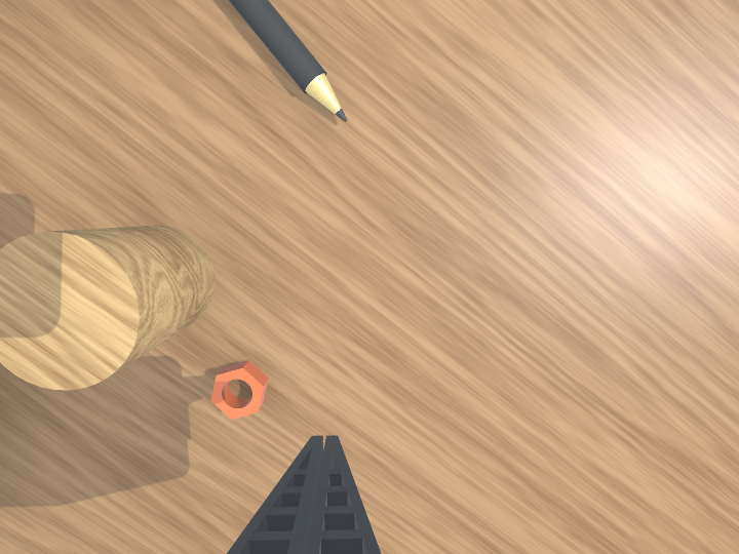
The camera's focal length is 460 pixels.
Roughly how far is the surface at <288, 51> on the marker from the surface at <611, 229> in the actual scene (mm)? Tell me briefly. Straight line: 143 mm.
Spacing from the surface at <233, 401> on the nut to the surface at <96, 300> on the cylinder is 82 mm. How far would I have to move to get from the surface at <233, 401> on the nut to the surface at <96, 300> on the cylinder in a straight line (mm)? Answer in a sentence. That's given as 82 mm.
